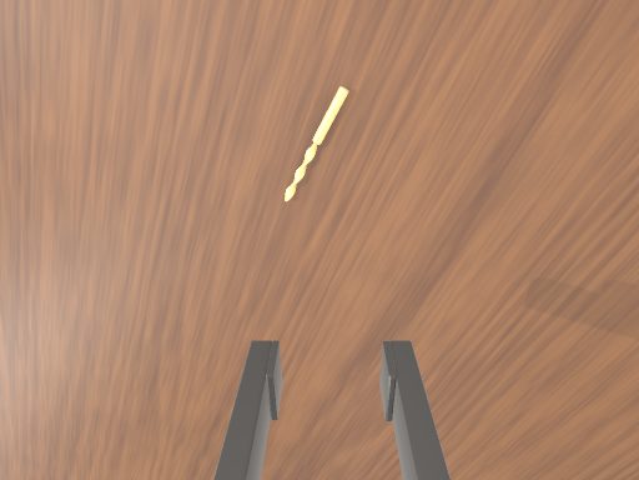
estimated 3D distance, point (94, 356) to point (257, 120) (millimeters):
245
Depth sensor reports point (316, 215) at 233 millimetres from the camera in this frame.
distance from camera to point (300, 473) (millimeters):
353
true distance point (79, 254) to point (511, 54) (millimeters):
305
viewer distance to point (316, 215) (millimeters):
233
